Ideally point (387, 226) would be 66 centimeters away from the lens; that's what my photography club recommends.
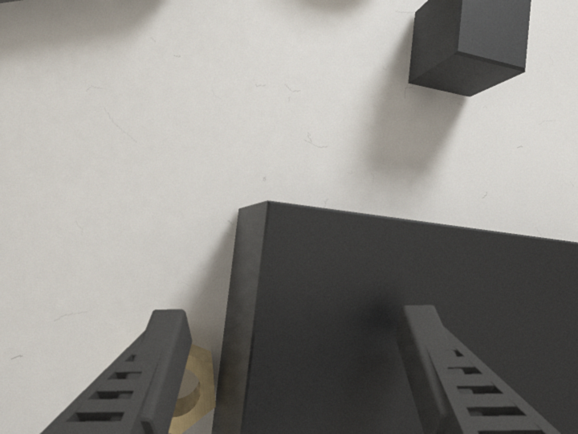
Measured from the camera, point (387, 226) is 12 centimeters away.
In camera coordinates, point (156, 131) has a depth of 17.5 centimeters.
